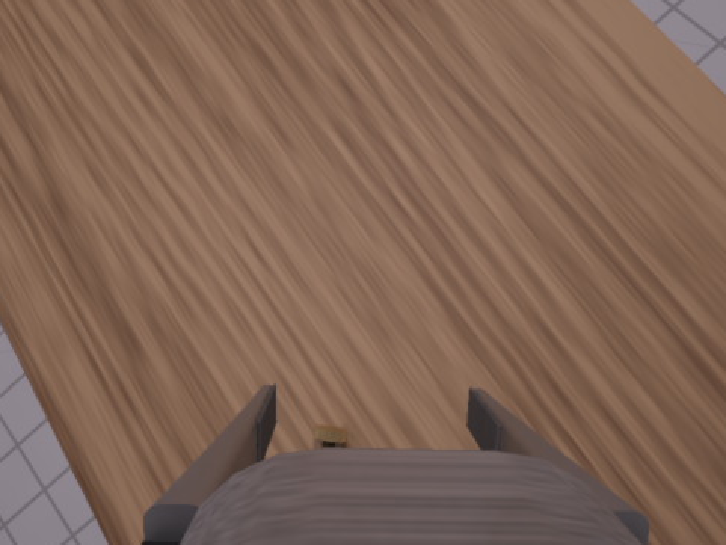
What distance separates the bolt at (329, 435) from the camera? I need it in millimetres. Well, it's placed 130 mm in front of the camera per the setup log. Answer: 130
